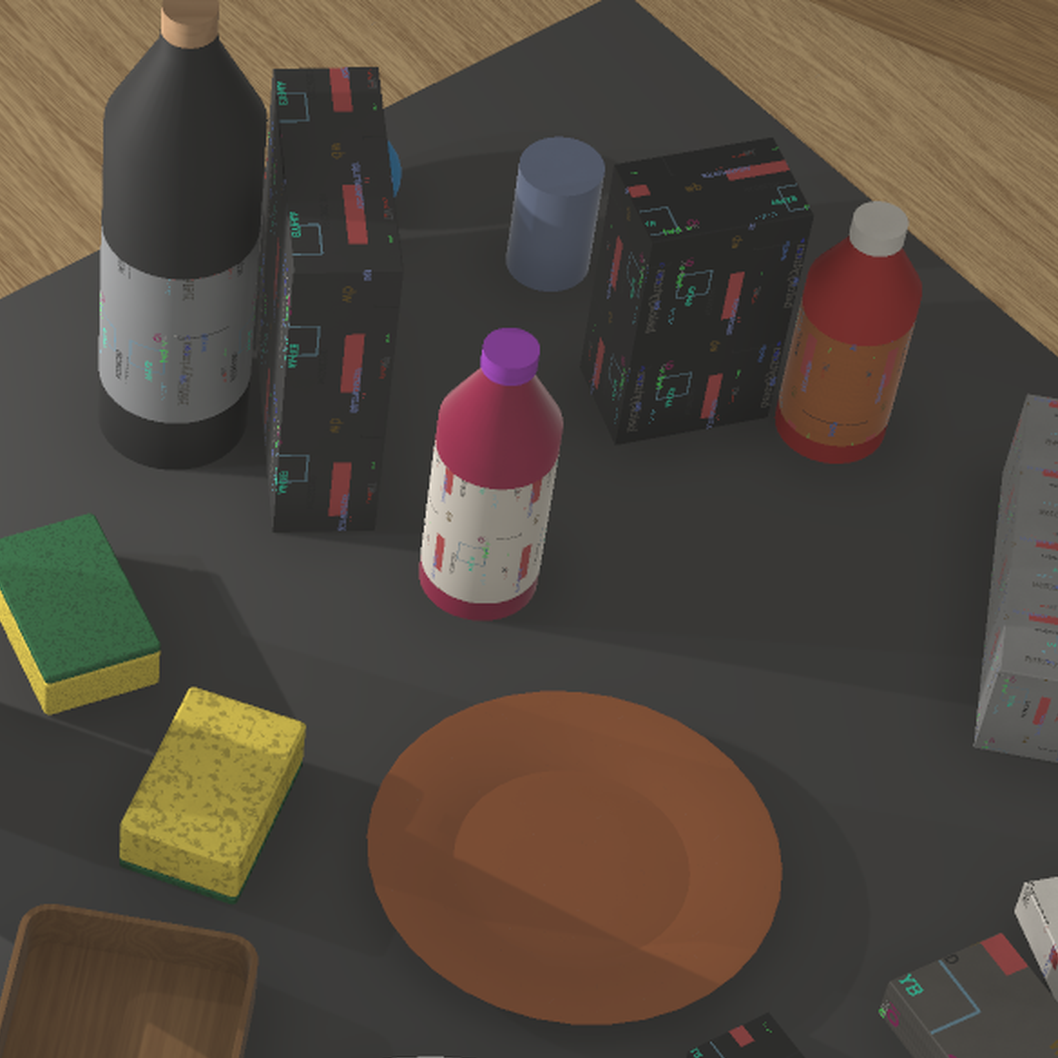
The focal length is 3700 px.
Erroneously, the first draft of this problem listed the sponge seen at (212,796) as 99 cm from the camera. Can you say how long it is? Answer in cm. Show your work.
Distance from the camera ≈ 197.0 cm
Edges: (169, 883), (253, 706)
Size in pixels = √((253 - 169)² + (883 - 706)²) = 196 px
Real size = distance from the camera · size in pixels / focal length = 197.0 · 196 / 3700 = 10.4 cm
